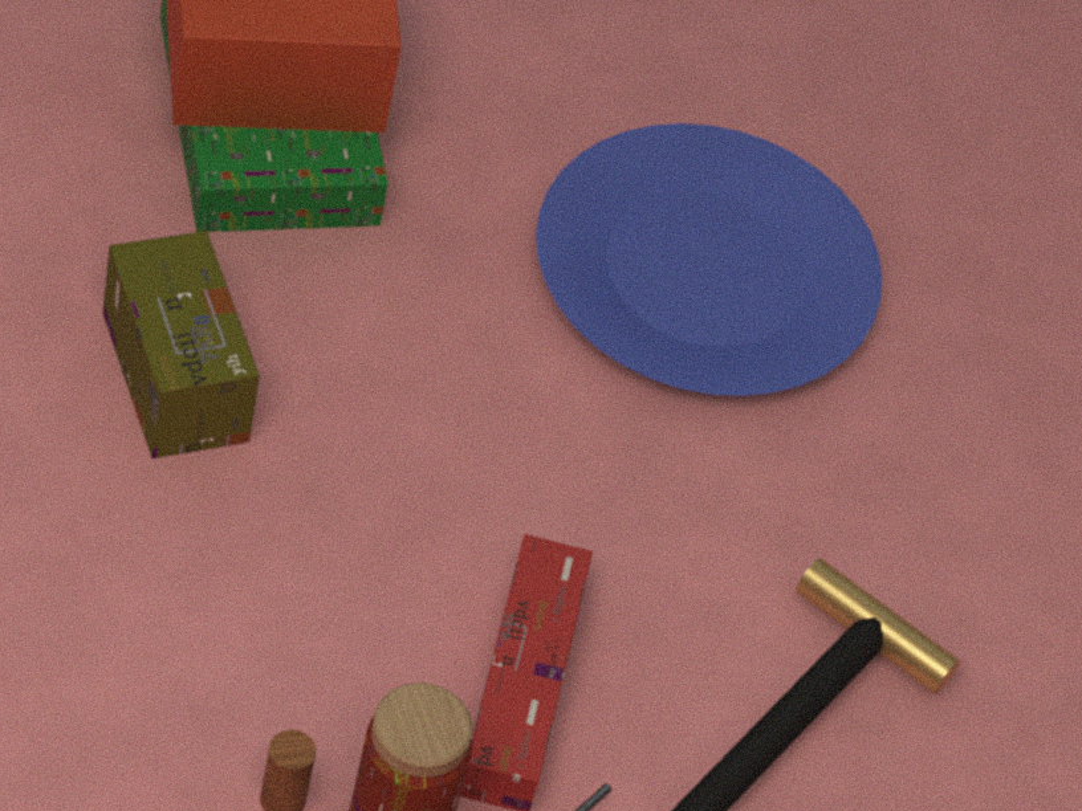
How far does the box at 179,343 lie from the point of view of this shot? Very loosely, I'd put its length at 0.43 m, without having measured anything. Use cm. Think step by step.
Physical span ≈ 13.7 cm
Endpoints: (145, 240), (215, 447)
Span in the image = sqrt((215 - 145)^2 + (447 - 240)^2) = 219 px
Focal length ≈ 3660 px
Depth = focal length * physical span / span in the image = 3660 * 13.7 / 219 = 229.0 cm
